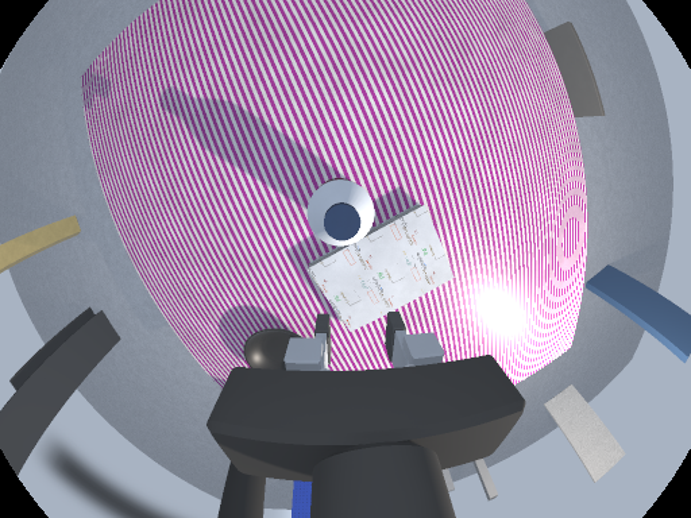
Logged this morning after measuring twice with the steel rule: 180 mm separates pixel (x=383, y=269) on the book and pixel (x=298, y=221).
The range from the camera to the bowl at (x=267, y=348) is 536 mm.
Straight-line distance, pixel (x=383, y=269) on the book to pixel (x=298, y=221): 180 mm.
